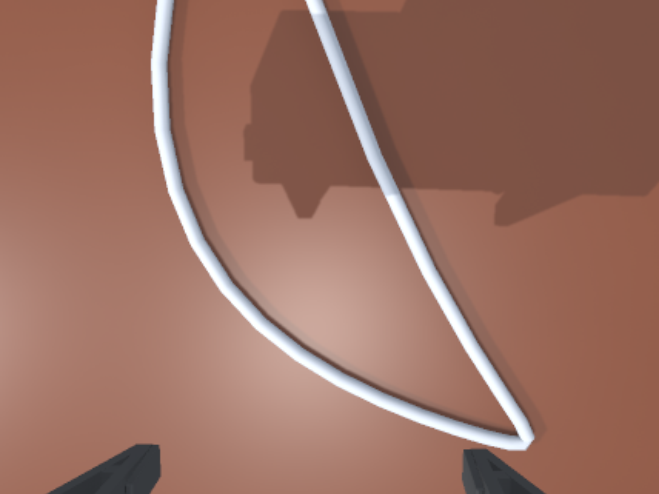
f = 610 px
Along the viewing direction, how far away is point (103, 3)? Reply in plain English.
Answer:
Roughly 8.5 inches.
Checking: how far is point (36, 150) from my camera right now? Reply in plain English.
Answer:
About 9 inches from the camera.
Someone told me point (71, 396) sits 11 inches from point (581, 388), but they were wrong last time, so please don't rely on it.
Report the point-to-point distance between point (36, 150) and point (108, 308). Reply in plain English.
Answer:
Around 2.5 inches, point to point.
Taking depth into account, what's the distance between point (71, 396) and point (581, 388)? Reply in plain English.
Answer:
Estimated: 7.7 inches.
